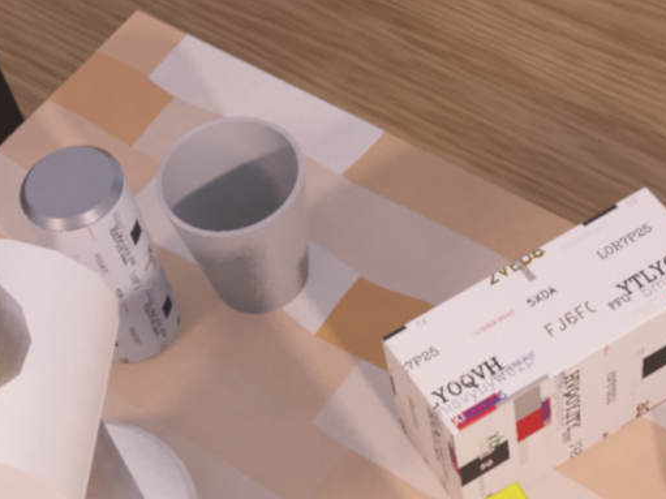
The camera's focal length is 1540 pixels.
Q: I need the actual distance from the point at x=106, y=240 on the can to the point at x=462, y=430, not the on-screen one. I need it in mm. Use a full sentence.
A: The segment joining the point at x=106, y=240 on the can and the point at x=462, y=430 has a length of 201 mm.
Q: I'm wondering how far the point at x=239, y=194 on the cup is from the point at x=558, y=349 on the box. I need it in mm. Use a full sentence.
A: The straight-line distance between the point at x=558, y=349 on the box and the point at x=239, y=194 on the cup is 229 mm.
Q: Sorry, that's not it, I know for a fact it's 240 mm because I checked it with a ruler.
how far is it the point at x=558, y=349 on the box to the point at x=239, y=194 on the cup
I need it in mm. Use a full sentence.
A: Going straight from the point at x=558, y=349 on the box to the point at x=239, y=194 on the cup covers 240 mm.
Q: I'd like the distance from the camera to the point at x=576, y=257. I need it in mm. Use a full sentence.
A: The distance from the camera to the point at x=576, y=257 is 777 mm.
